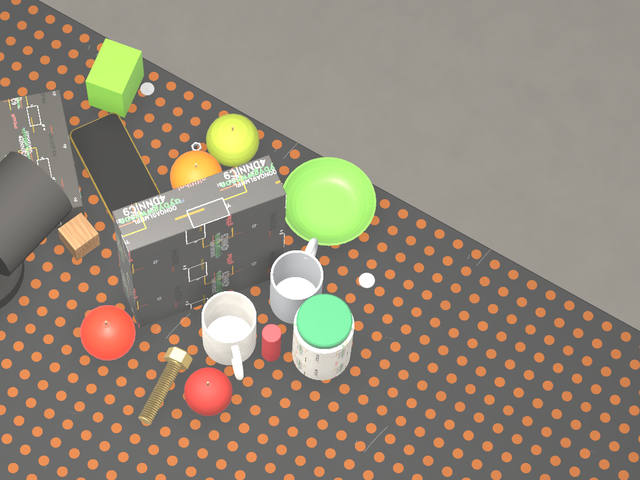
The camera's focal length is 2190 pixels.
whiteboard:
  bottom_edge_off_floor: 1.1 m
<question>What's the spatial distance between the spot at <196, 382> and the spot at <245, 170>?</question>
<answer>Approx. 0.31 m.</answer>
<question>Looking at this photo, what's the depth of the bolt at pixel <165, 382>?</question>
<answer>Approx. 2.89 m.</answer>
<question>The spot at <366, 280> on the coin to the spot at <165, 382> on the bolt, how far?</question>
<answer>Approx. 0.31 m.</answer>
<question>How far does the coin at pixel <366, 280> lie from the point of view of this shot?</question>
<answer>Approx. 2.98 m.</answer>
